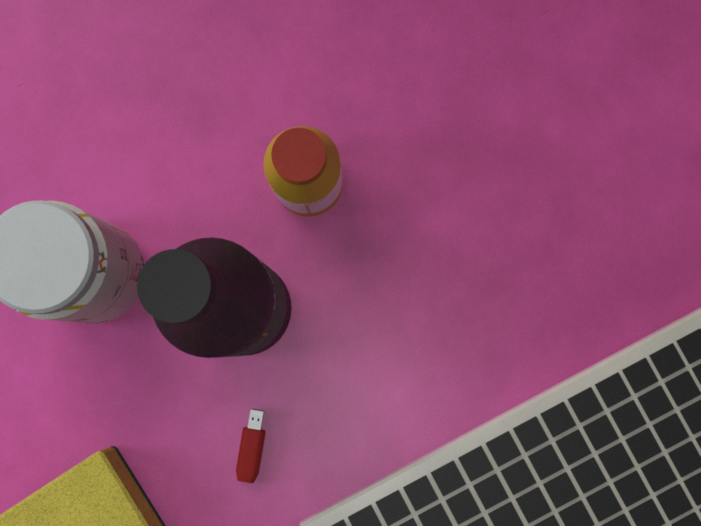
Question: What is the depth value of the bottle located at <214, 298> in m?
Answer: Roughly 0.422 meters.

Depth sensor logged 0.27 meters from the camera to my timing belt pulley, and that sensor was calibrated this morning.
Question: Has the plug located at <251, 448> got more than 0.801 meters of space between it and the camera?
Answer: no

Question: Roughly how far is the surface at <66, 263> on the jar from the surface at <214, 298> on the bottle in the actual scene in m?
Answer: I'd say 0.136 meters.

